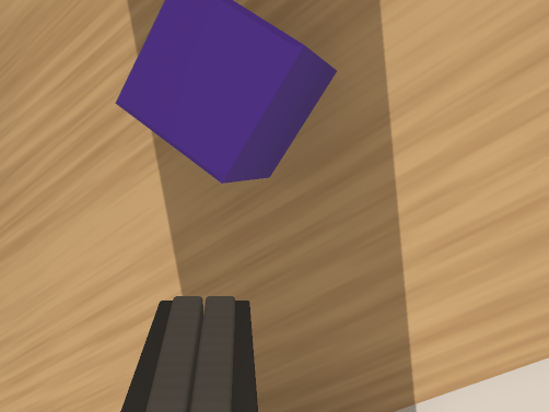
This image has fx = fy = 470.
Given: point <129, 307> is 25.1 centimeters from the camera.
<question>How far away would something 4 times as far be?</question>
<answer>100.4 centimeters</answer>
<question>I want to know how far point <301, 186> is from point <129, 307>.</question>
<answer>11.7 centimeters</answer>
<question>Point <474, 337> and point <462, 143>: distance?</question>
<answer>7.8 centimeters</answer>
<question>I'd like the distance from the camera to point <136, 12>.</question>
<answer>23.2 centimeters</answer>
